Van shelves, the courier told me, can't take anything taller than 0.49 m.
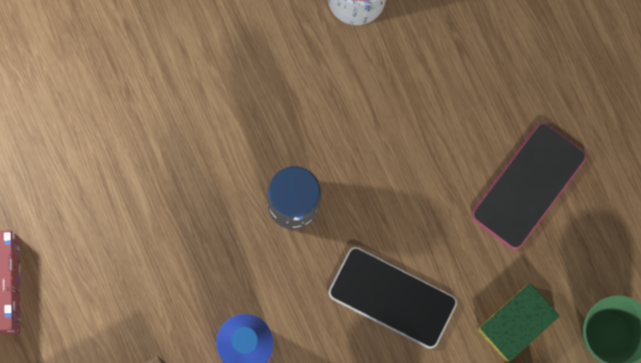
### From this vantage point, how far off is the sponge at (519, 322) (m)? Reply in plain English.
The z-distance from the camera to the sponge at (519, 322) is 2.08 m.

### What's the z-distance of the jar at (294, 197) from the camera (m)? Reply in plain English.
Seen from the camera, the jar at (294, 197) lies at a depth of 2.01 m.

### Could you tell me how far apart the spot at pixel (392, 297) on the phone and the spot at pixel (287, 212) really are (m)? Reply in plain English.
Measured point to point, the spot at pixel (392, 297) on the phone and the spot at pixel (287, 212) are 0.2 m apart.

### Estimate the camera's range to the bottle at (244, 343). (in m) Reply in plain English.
The z-distance from the camera to the bottle at (244, 343) is 1.93 m.

